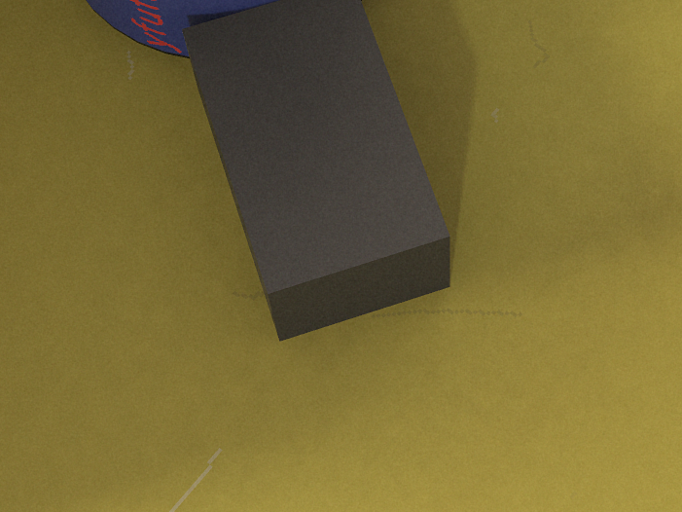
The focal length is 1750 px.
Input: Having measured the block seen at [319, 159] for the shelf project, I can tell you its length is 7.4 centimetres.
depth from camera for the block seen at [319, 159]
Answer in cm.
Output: 38.4 centimetres.
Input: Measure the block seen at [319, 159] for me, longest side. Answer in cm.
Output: 7.4 centimetres.
